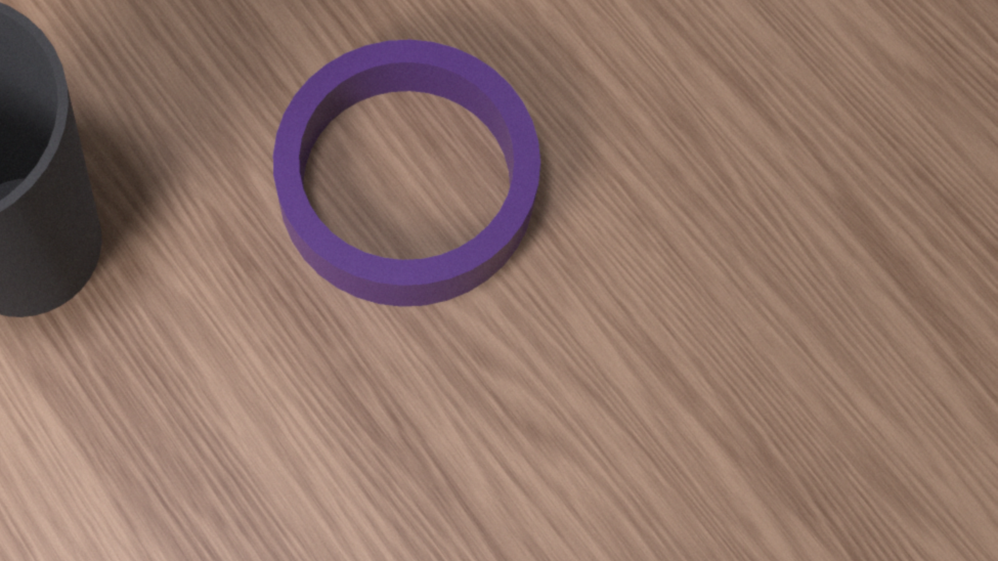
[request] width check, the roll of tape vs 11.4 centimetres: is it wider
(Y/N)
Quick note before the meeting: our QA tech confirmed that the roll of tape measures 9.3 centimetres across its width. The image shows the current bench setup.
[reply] N
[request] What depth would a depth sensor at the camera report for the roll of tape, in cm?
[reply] 55.2 centimetres
